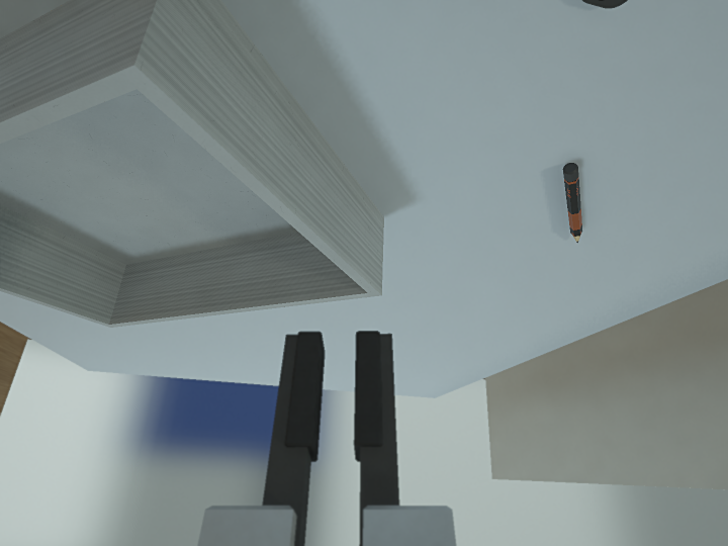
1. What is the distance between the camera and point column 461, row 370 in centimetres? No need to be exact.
77 cm
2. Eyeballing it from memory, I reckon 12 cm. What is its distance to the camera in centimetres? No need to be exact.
77 cm
